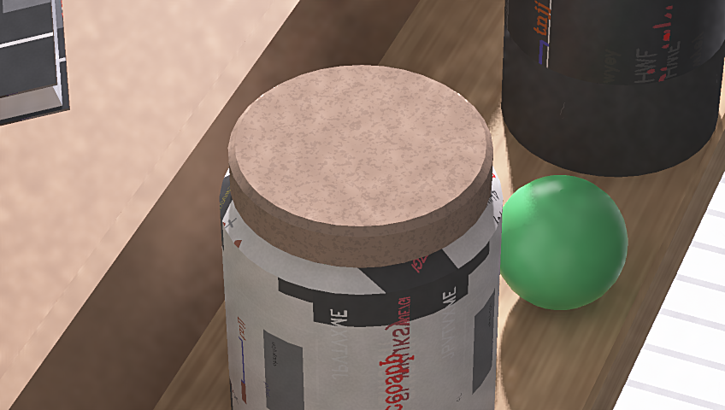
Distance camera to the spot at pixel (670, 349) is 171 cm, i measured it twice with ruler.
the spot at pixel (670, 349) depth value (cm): 171
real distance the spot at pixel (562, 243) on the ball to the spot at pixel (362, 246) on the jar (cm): 13
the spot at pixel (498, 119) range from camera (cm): 89
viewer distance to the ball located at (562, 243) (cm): 79
